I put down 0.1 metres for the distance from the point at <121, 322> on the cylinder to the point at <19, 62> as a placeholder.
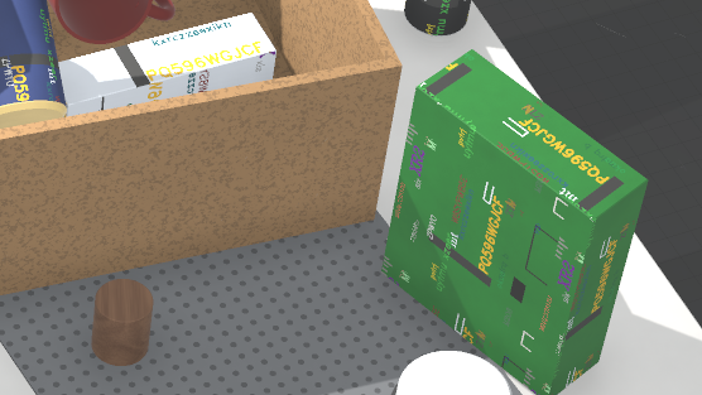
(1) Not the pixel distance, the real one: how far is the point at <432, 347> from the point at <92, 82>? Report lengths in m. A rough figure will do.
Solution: 0.3
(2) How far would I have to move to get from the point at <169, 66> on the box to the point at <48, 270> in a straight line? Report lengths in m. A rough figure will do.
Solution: 0.2
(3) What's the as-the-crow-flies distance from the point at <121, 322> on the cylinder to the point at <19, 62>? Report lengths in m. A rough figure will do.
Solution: 0.2
